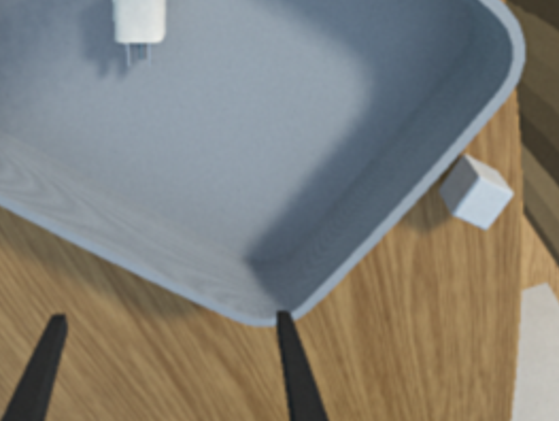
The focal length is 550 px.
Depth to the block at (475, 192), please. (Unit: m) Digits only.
0.368

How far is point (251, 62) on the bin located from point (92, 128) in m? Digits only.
0.117

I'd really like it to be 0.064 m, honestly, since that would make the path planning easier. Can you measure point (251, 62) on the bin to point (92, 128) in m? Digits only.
0.117

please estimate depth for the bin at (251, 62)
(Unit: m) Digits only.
0.339

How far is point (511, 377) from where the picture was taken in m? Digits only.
0.549

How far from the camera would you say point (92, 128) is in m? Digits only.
0.355

